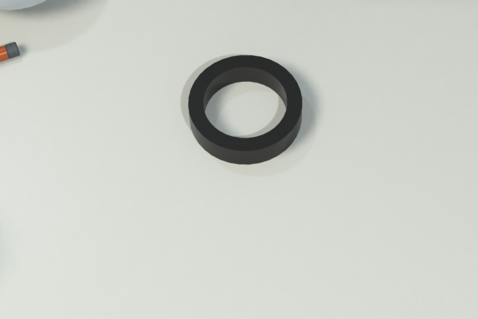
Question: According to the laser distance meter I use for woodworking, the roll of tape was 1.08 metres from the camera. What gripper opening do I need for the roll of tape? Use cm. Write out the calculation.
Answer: Depth ~ 108.0 cm (your figure)
Edges: (188, 109), (301, 109)
Size in pixels = 301 - 188 = 113 px
Focal length ~ 1340 px
Real size = depth * size in pixels / focal length = 108.0 * 113 / 1340 = 9.1 cm
